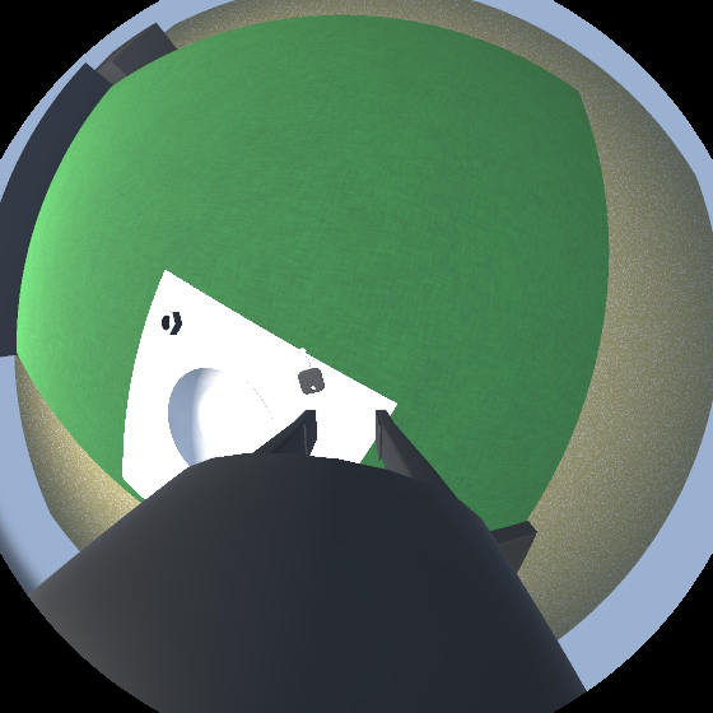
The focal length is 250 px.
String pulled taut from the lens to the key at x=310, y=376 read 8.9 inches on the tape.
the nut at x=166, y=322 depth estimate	8.9 inches
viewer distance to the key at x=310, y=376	8.9 inches
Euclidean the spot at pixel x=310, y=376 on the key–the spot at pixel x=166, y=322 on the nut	7.1 inches
